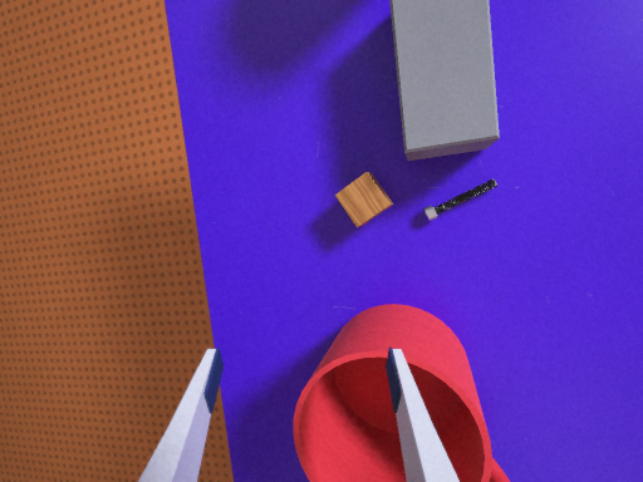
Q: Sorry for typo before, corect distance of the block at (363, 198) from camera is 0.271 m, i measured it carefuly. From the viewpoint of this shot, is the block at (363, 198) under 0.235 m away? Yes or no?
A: no
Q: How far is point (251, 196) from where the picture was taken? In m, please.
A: around 0.329 m
